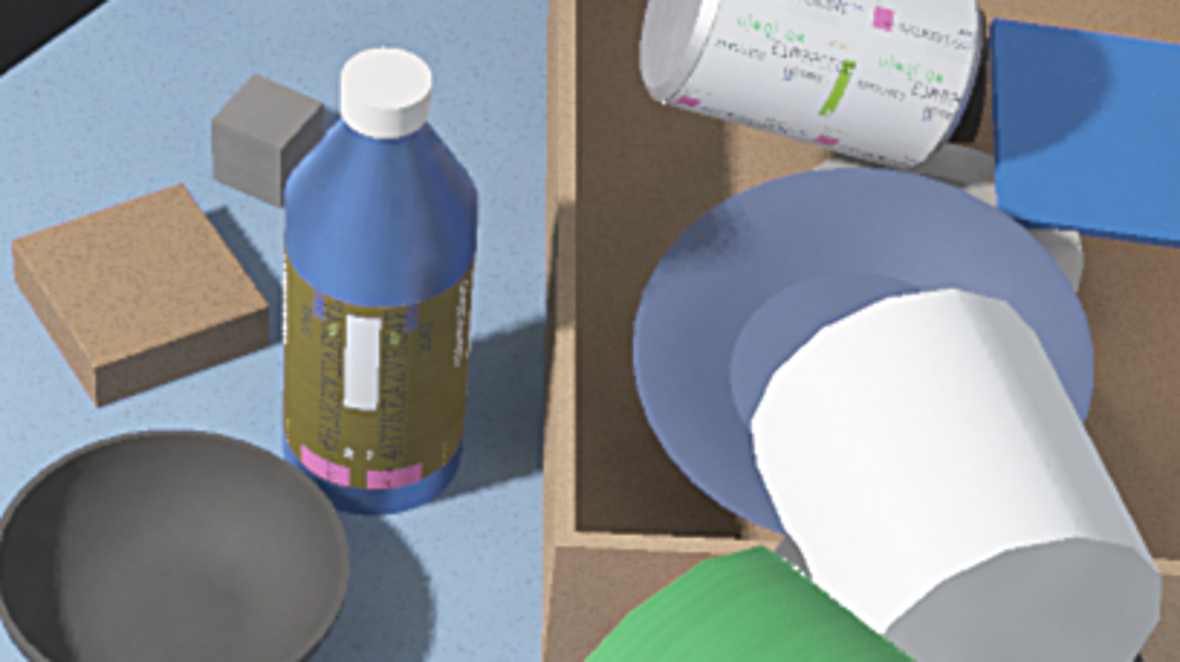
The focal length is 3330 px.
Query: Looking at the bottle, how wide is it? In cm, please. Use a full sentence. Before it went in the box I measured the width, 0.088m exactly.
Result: The width across the bottle works out to 8.8 centimetres.
